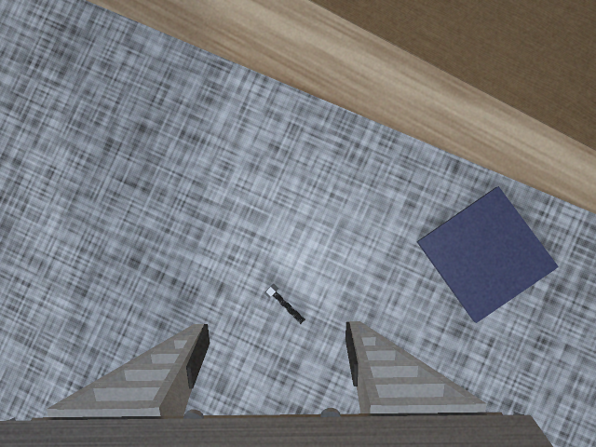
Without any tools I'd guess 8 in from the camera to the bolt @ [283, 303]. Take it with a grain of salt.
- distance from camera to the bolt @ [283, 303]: 10 in
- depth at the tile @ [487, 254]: 10 in
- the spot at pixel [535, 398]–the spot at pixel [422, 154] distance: 7 in
